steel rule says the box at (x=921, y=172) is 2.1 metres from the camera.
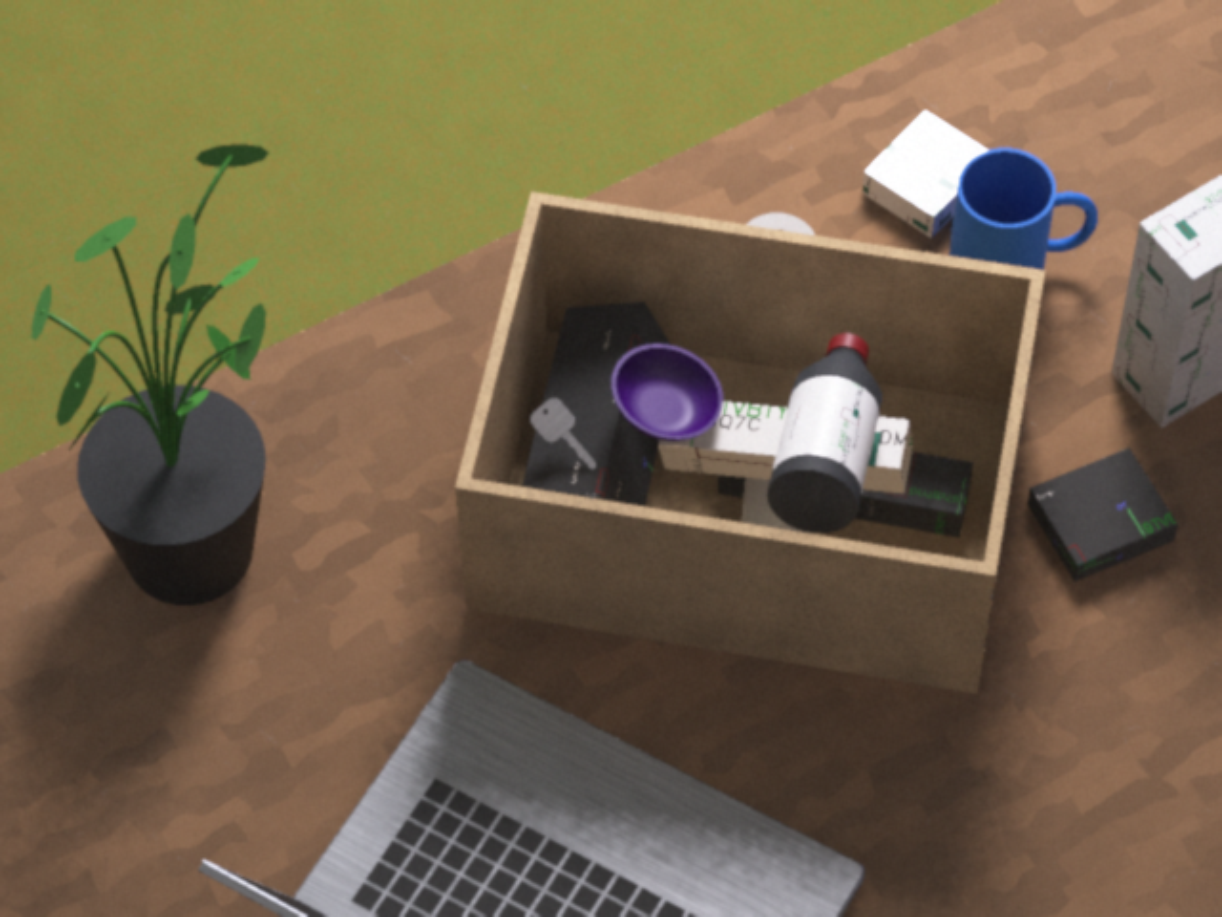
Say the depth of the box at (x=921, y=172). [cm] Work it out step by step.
Distance from the camera ≈ 210.0 cm (your figure)
So the depth is 210.0 cm.
